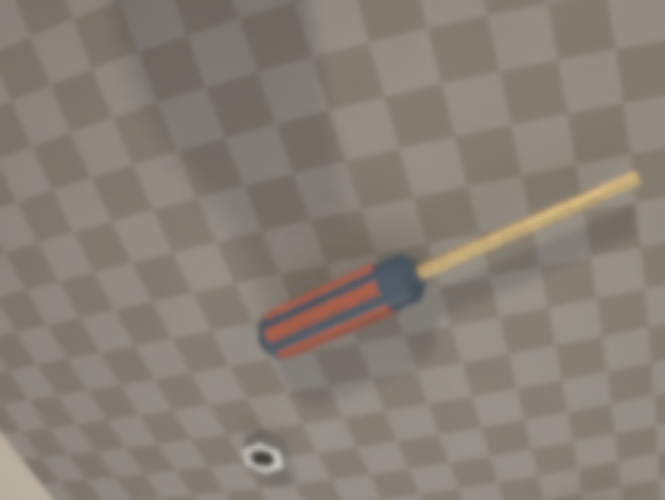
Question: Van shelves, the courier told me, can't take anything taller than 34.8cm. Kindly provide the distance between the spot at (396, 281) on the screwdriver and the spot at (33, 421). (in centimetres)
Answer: 15.5

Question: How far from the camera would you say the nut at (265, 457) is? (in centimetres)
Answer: 24

